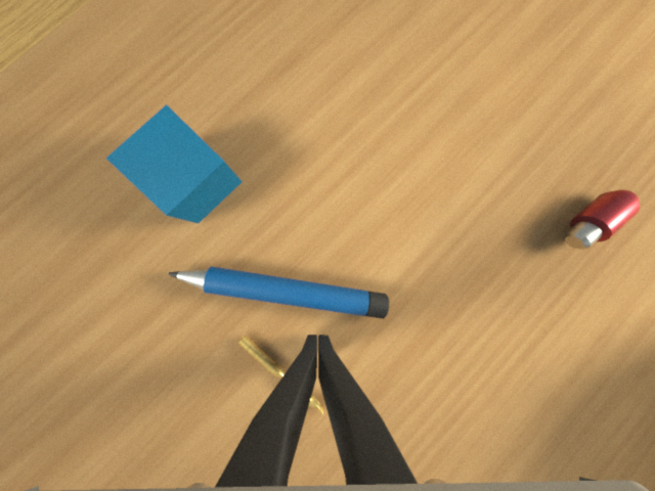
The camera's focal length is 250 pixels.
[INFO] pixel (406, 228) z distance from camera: 0.158 meters
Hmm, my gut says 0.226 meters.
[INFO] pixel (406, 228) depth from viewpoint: 0.158 meters
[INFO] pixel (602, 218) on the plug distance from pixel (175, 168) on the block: 0.234 meters
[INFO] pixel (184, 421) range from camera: 0.143 meters
